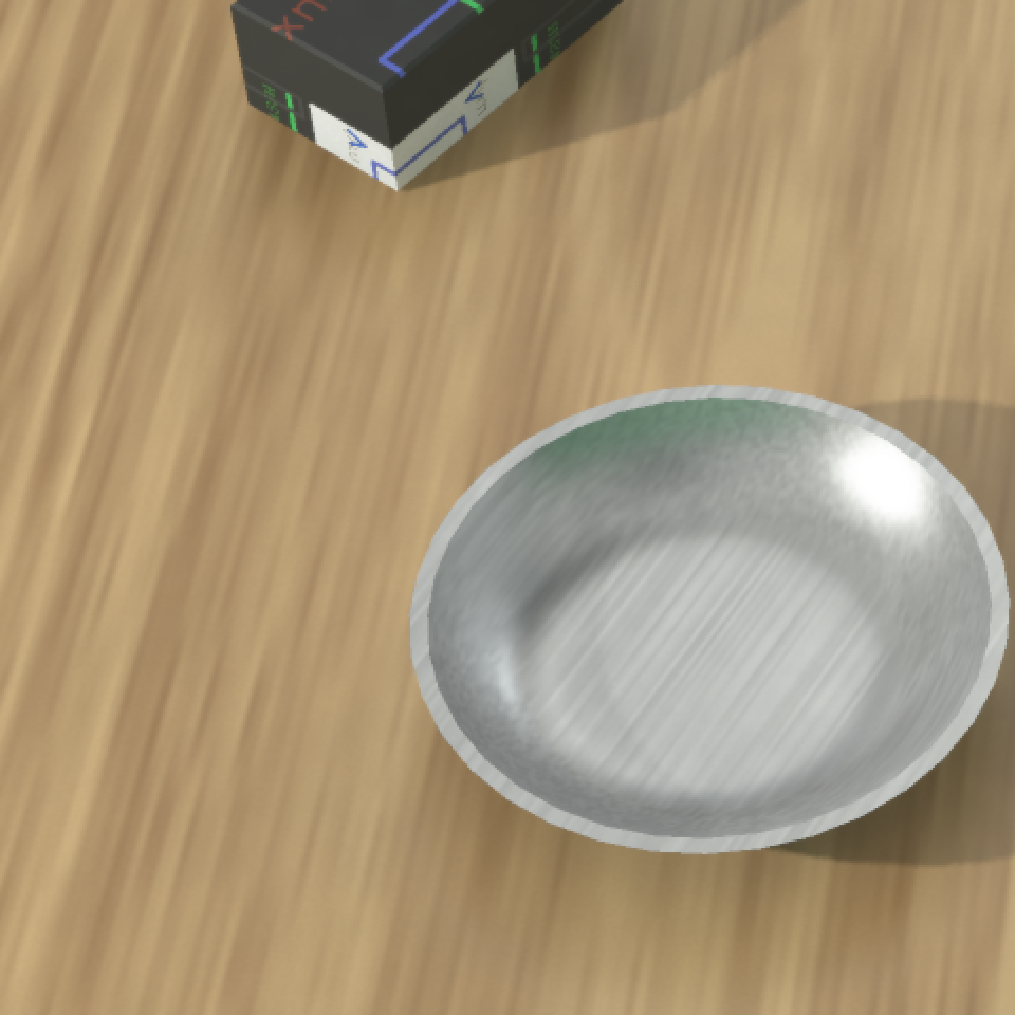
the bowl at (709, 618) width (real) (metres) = 0.1
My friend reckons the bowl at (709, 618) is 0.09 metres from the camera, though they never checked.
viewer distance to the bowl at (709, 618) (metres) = 0.7
